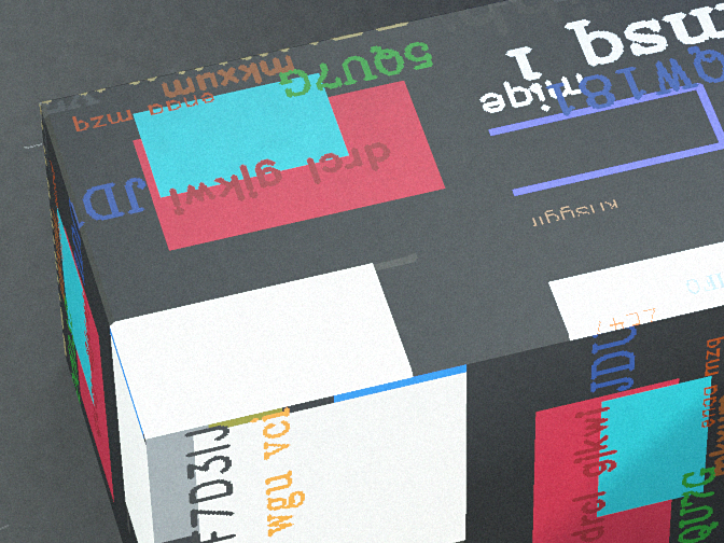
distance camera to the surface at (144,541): 75 cm
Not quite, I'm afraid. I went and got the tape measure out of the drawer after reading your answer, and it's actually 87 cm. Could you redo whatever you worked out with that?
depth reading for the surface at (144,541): 87 cm
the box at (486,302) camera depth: 85 cm
